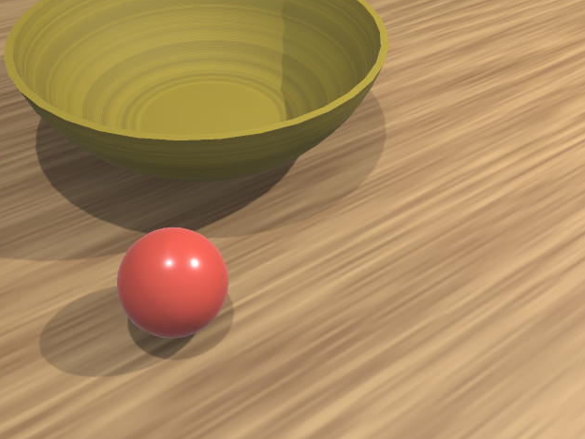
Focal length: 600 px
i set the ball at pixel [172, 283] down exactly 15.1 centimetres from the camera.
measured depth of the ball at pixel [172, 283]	15.1 centimetres.
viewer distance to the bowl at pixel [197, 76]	26.5 centimetres.
